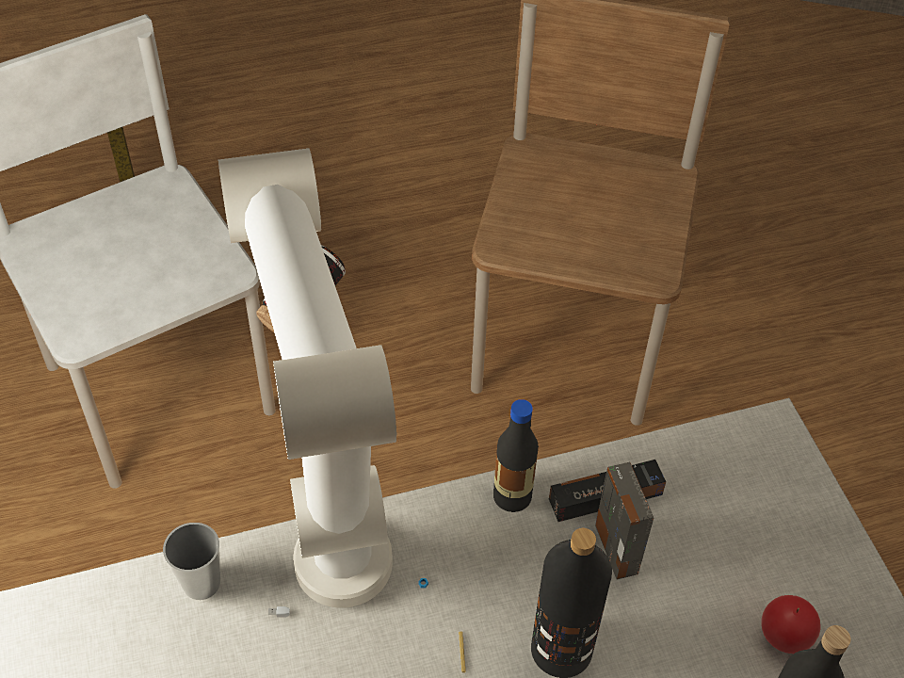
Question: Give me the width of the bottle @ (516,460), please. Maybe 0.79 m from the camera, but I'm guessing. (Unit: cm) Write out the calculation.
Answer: Depth ~ 184.1 cm
Endpoints: (496, 453), (535, 457)
Span in the image = sqrt((535 - 496)**2 + (457 - 453)**2) = 39 px
Focal length ~ 1270 px
Physical span = depth * span in the image / focal length = 184.1 * 39 / 1270 = 5.7 cm
